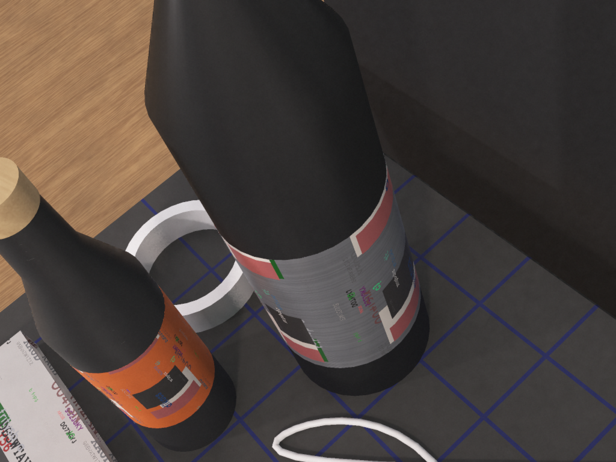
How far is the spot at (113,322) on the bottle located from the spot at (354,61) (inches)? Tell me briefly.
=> About 6.6 inches apart.
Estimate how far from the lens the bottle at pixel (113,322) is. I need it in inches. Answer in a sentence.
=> The depth is 15.1 inches.
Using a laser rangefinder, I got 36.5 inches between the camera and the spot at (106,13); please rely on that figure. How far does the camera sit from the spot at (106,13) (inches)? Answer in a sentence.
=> That's given as 36.5 inches.
